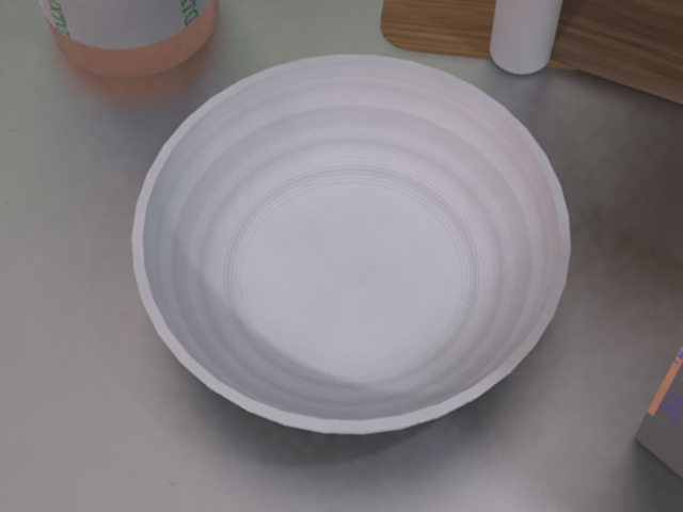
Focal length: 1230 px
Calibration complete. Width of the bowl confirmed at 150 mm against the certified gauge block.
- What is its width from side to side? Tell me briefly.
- It's 150 mm.
